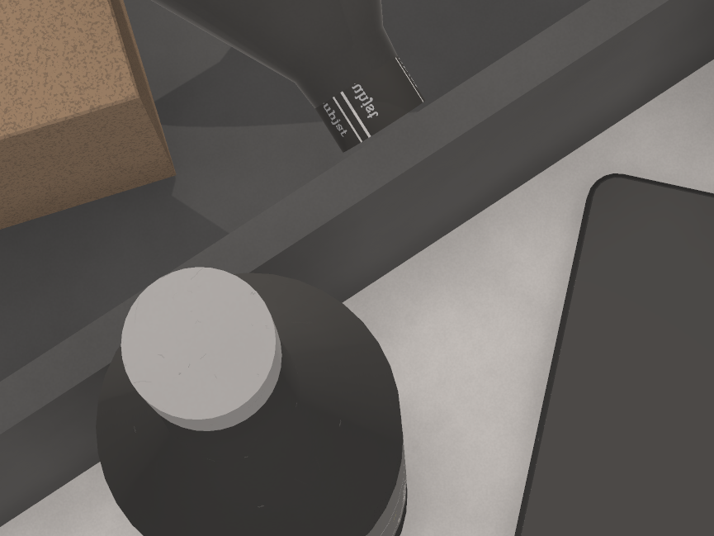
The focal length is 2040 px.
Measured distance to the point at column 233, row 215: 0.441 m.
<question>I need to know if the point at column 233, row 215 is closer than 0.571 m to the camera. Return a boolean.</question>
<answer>True</answer>
